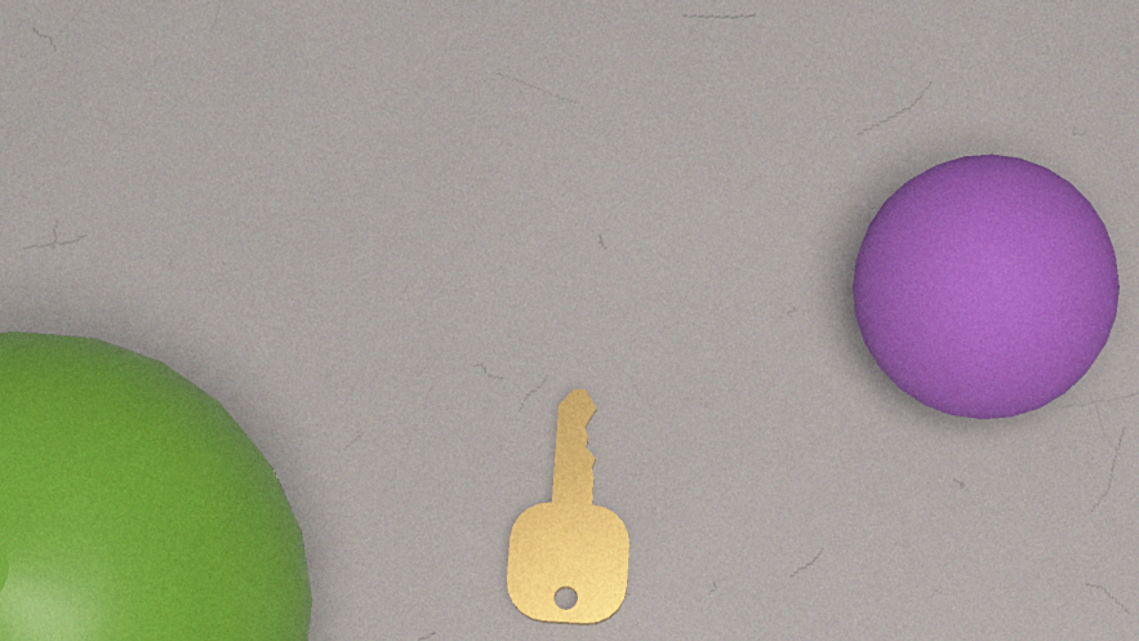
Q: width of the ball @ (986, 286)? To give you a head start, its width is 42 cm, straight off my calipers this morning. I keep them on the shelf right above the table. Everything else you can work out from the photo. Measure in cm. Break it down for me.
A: 42 cm can't be right, so I'll go by the picture.
Distance ≈ 39.4 cm
Edge pixels: (892, 380), (1080, 192)
Span in the image = √((1080 − 892)² + (380 − 192)²) = 266 px
Focal length ≈ 2480 px
Actual span = distance × span in the image / focal length = 39.4 × 266 / 2480 = 4.2 cm
